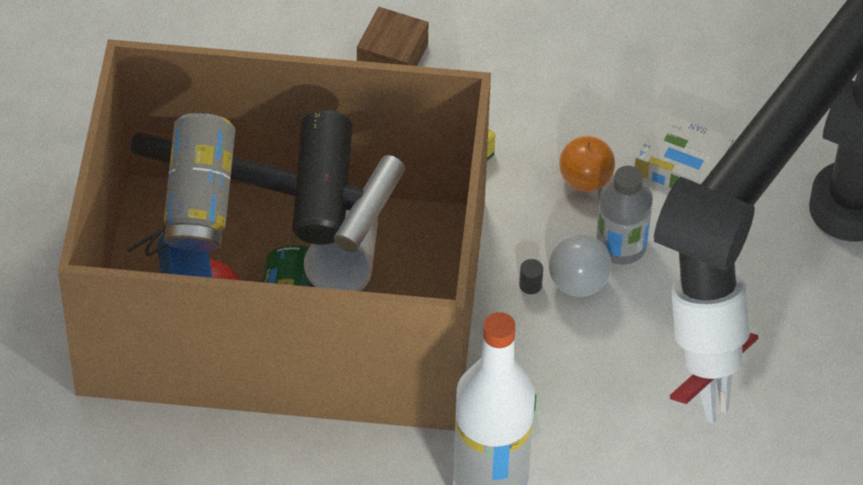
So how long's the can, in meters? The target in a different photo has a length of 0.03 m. 0.14 m.
